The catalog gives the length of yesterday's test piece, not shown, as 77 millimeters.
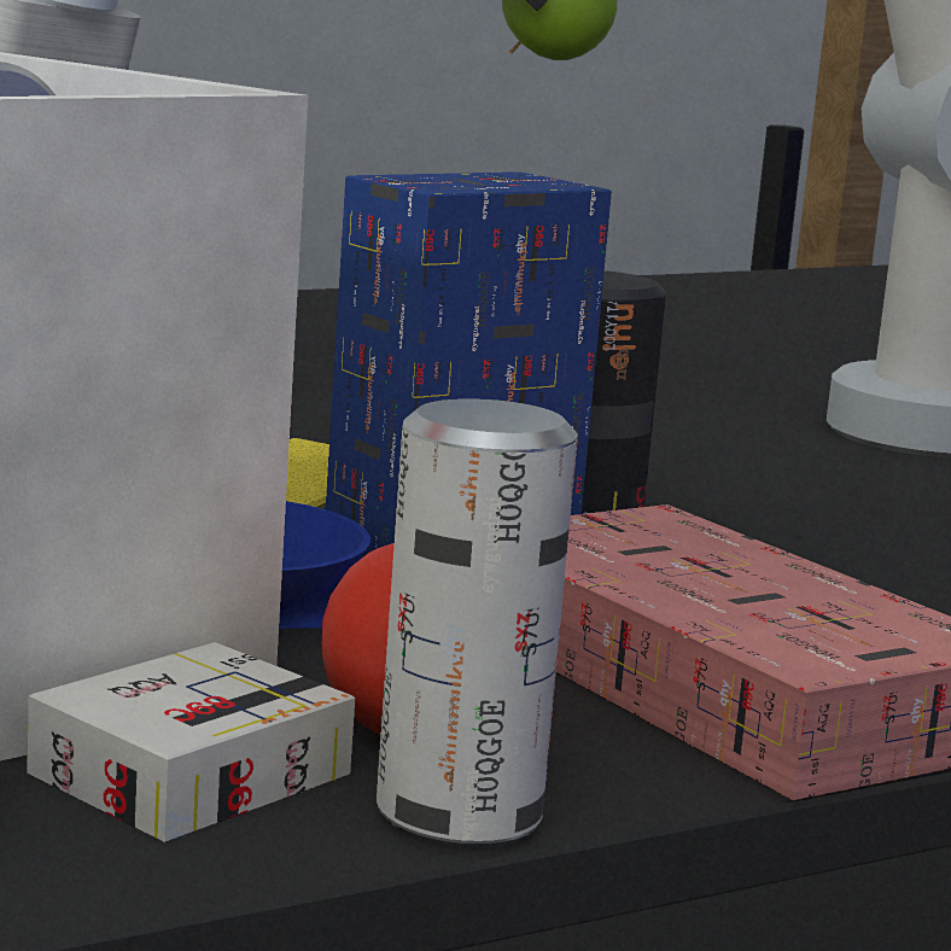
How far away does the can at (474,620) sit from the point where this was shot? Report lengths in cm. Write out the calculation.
Actual span ~ 13.9 cm
Edges: (451, 847), (493, 400)
Apparent span = sqrt((493 - 451)**2 + (847 - 400)**2) = 449 px
Focal length ~ 2030 px
Depth = focal length * actual span / apparent span = 2030 * 13.9 / 449 = 62.8 cm
